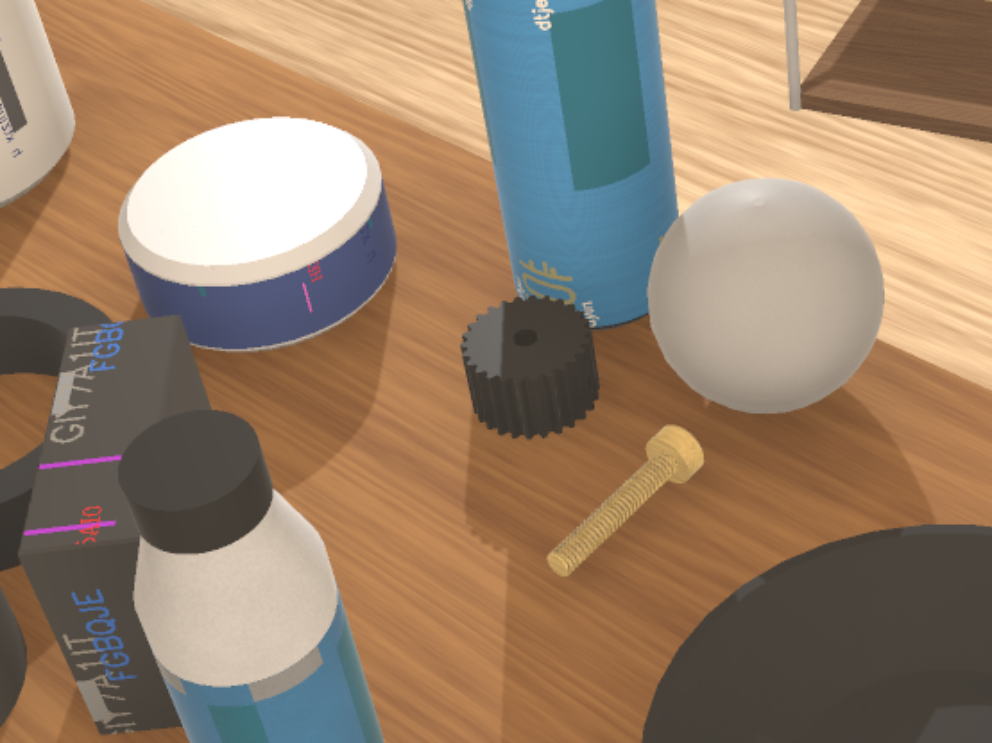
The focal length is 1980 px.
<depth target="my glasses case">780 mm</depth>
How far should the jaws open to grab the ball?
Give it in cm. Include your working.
Depth ~ 54.3 cm
Edges: (649, 295), (883, 295)
Span in pixels = 883 - 649 = 234 px
Physical span = depth * span in pixels / focal length = 54.3 * 234 / 1980 = 6.4 cm
